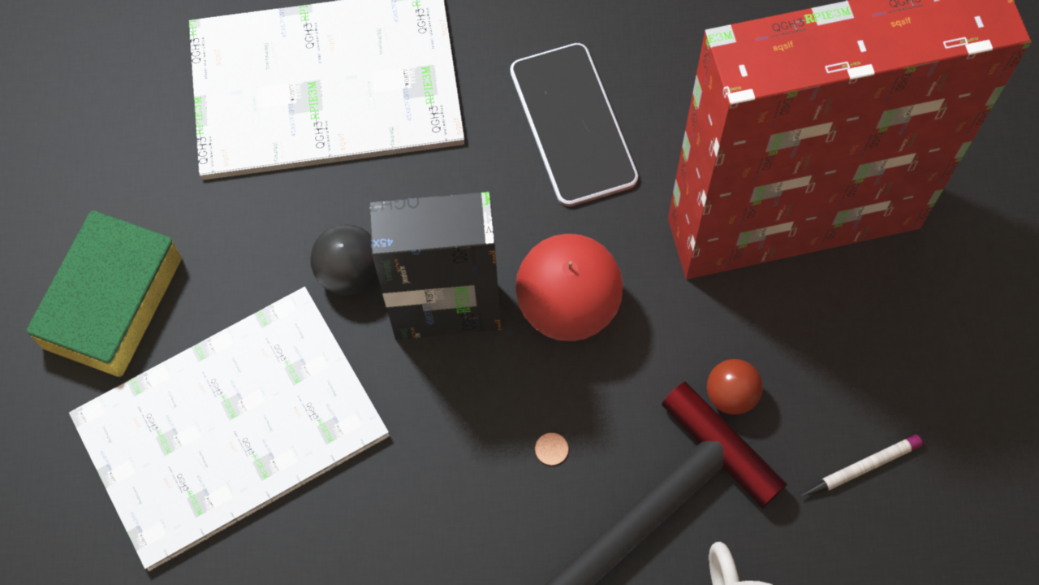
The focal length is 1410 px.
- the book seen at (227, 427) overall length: 0.207 m
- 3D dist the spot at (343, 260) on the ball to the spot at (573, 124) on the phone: 0.237 m
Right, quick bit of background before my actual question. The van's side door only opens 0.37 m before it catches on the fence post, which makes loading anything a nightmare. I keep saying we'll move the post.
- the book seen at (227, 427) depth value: 1.101 m
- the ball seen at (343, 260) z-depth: 1.106 m
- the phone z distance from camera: 1.201 m
